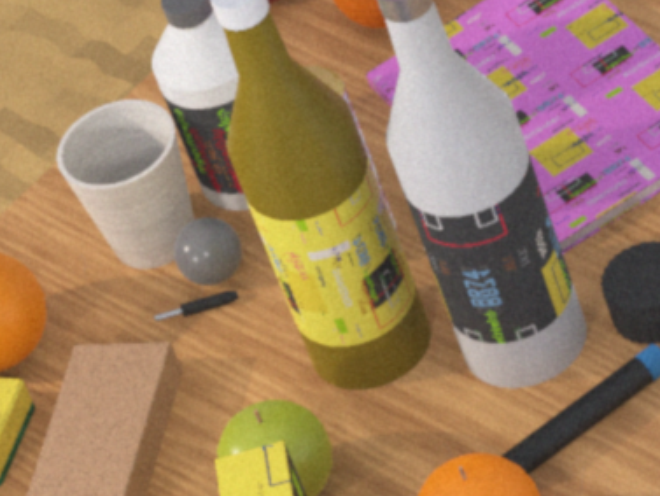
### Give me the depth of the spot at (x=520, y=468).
about 270 cm

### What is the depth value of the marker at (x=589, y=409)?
about 277 cm

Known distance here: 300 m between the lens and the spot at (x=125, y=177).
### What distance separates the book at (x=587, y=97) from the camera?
about 296 cm

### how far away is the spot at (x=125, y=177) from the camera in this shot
Roughly 299 cm. The 300 m figure must have the wrong number or unit.

